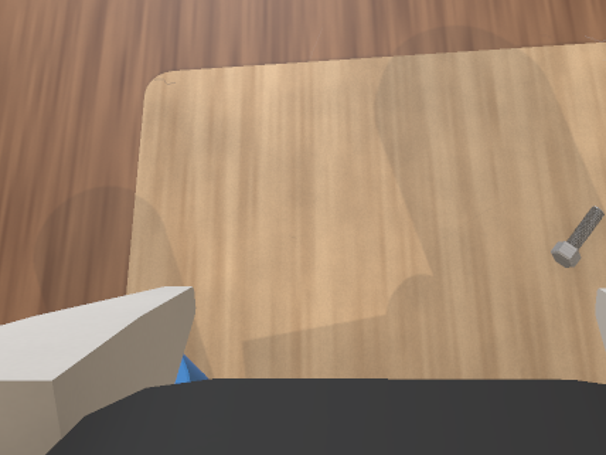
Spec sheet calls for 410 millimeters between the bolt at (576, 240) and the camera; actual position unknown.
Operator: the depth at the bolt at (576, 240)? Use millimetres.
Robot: 296 millimeters
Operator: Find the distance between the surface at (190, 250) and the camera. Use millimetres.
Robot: 326 millimeters
